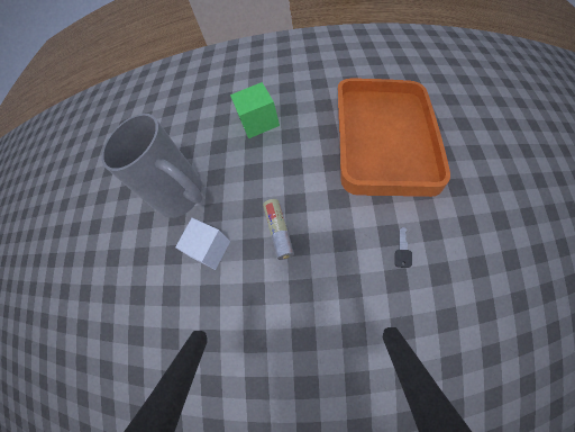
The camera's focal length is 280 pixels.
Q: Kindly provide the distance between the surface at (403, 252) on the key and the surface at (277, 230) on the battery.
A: approx. 13.5 centimetres
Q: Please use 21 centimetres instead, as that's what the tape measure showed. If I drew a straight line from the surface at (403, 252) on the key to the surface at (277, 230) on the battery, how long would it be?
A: 21 centimetres
